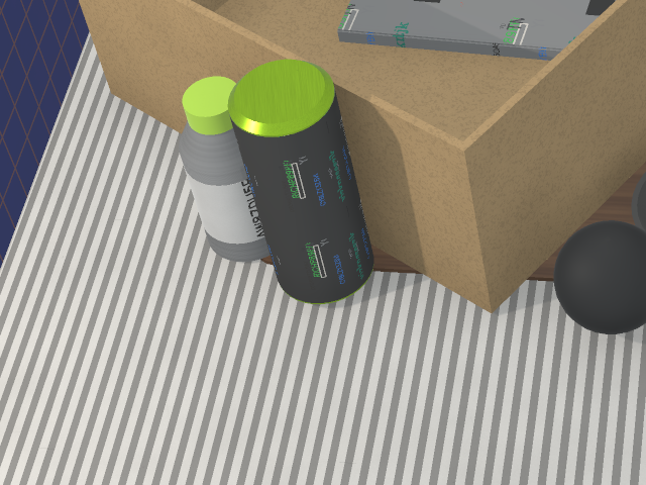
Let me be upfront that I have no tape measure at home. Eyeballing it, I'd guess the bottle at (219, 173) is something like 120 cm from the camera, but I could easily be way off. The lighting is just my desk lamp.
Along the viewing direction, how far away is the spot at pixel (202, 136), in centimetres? 98 cm
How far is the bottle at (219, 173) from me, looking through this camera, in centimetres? 98 cm
